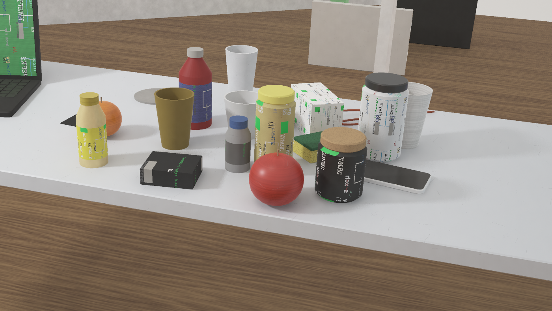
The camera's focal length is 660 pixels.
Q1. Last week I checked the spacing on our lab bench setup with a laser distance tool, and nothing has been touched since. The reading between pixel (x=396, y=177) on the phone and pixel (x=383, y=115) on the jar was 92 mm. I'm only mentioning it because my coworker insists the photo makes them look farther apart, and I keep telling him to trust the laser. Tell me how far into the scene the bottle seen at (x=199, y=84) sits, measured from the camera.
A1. ~1021 mm

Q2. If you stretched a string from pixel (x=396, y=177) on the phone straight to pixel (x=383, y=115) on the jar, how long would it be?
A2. 92 mm

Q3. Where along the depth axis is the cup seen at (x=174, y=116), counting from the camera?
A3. ~948 mm

